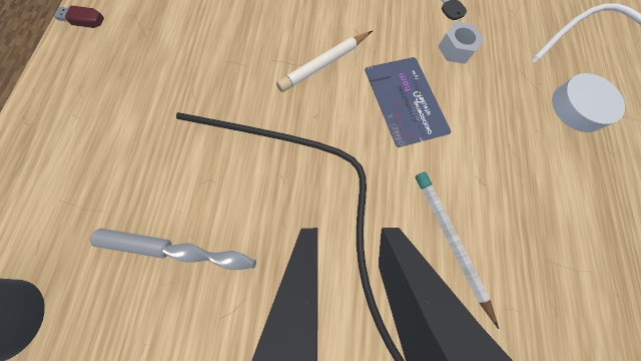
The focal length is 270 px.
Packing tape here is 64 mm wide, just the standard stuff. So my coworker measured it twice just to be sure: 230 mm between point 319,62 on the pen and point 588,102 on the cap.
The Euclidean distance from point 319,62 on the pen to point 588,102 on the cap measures 230 mm.
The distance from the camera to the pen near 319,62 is 231 mm.
